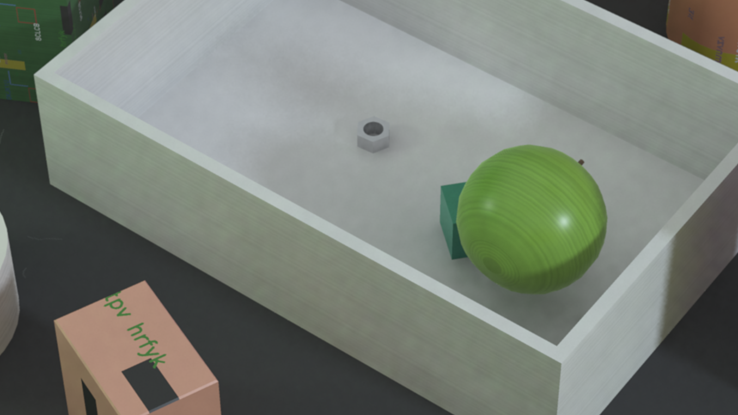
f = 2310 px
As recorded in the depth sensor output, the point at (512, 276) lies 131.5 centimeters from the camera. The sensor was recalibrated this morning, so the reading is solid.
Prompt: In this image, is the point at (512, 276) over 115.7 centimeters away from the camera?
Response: yes

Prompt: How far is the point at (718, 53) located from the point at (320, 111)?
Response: 25.9 centimeters

